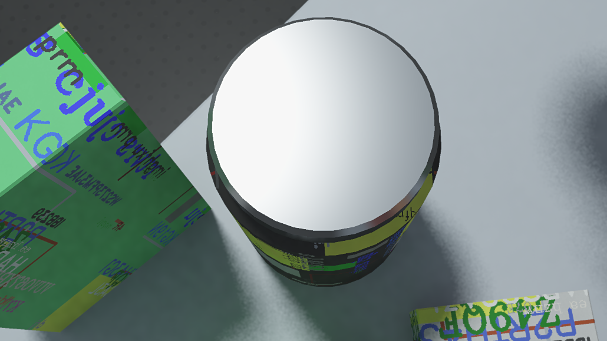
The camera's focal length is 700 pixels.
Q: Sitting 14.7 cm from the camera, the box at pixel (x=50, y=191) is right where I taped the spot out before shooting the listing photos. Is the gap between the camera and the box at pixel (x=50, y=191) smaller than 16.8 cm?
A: yes
